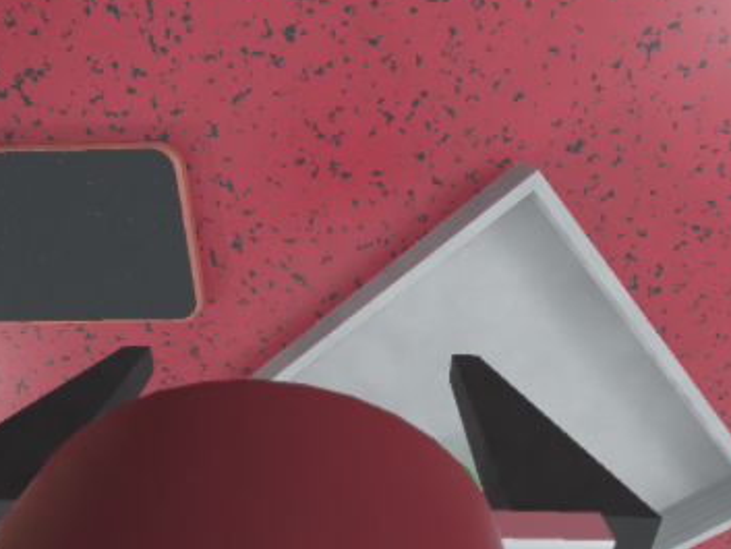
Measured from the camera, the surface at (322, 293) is 22.3cm away.
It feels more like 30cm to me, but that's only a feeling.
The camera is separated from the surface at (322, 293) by 22.3cm.
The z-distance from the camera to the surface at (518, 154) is 20.3cm.
